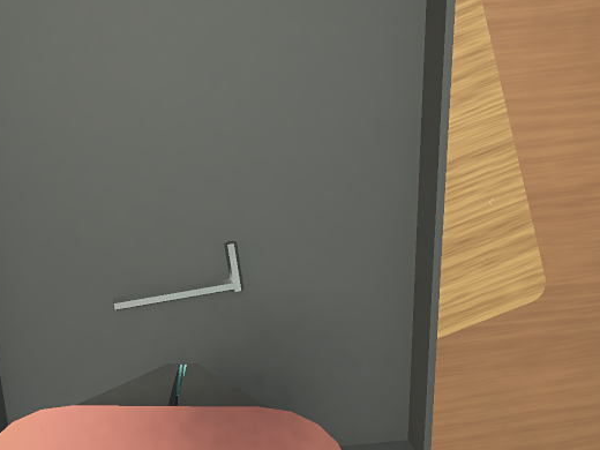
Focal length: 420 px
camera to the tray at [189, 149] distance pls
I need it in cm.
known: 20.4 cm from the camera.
20.4 cm.
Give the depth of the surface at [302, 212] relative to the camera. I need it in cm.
22.6 cm.
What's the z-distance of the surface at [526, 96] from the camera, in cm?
24.5 cm.
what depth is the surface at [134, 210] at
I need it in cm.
20.4 cm.
